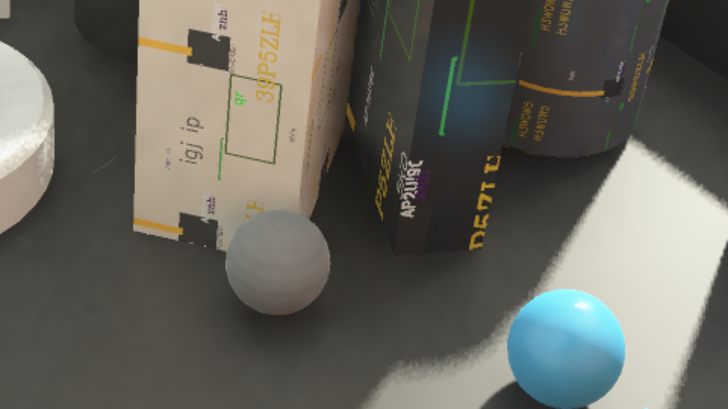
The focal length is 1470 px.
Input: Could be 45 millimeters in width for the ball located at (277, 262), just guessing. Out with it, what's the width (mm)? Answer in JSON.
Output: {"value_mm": 38}
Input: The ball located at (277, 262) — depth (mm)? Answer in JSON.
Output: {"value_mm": 539}
